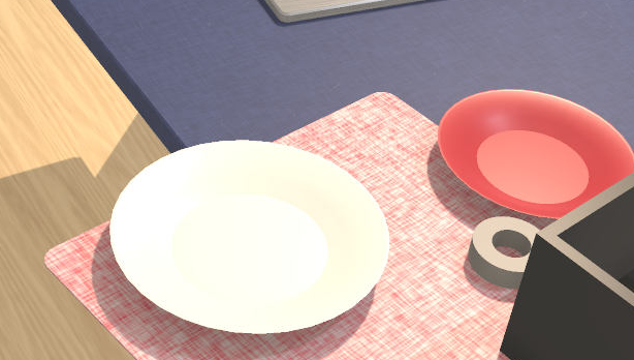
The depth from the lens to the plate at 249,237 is 90 centimeters.
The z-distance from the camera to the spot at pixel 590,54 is 116.8 centimeters.
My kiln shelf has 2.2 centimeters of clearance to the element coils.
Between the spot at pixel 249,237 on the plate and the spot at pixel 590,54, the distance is 46.4 centimeters.
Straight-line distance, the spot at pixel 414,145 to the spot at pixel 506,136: 8.8 centimeters.
